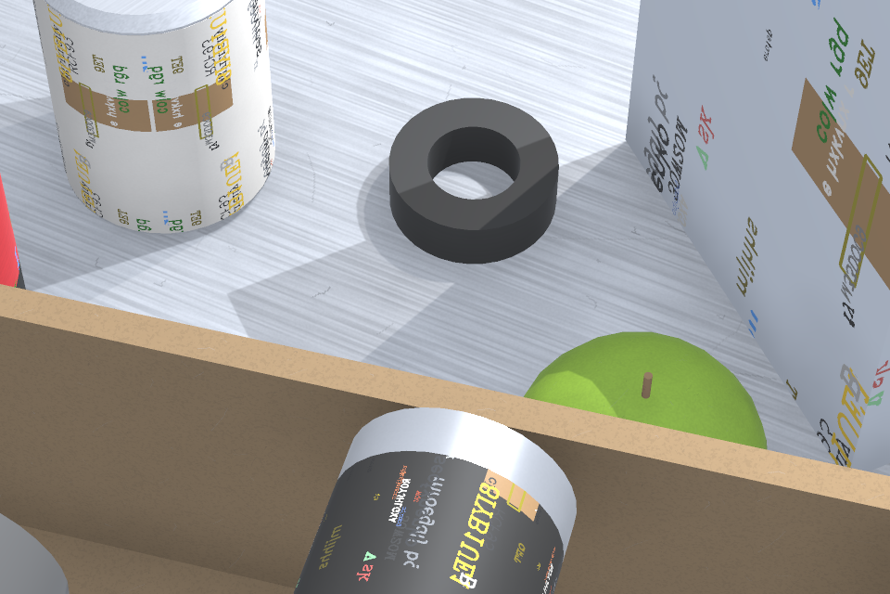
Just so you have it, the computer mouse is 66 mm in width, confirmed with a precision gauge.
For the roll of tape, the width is 57 mm.
